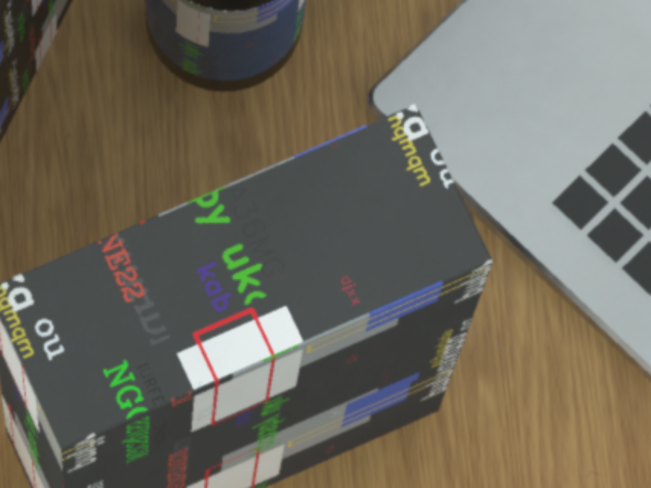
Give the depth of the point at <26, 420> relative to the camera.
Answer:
~1.32 m
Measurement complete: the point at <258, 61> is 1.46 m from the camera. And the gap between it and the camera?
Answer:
1.46 m
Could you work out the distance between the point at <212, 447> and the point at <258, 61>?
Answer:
~0.2 m
